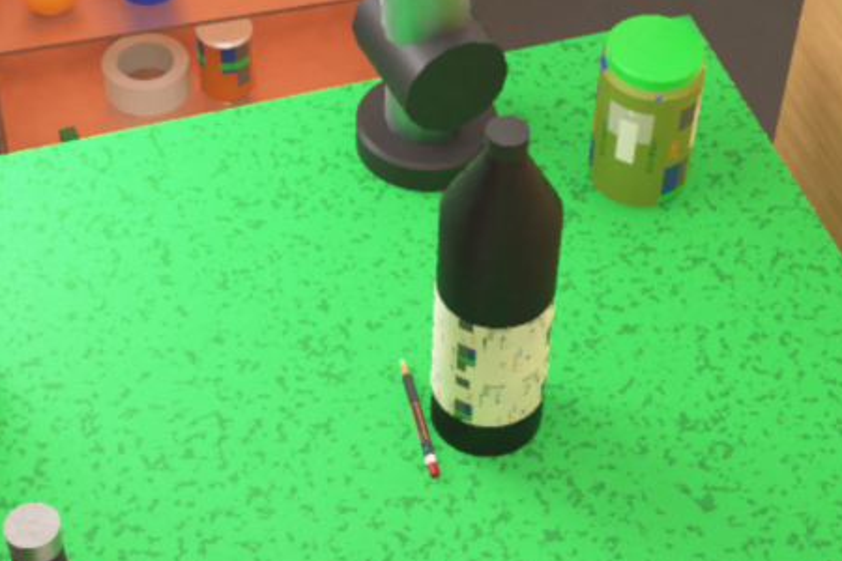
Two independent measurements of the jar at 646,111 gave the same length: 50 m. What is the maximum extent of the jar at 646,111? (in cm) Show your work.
50 m can't be right, so I'll go by the picture.
Depth ≈ 167.7 cm
Edges: (630, 204), (661, 17)
Size in pixels = √((661 - 630)² + (204 - 17)²) = 190 px
Focal length ≈ 1970 px
Real size = depth × size in pixels / focal length = 167.7 × 190 / 1970 = 16.2 cm
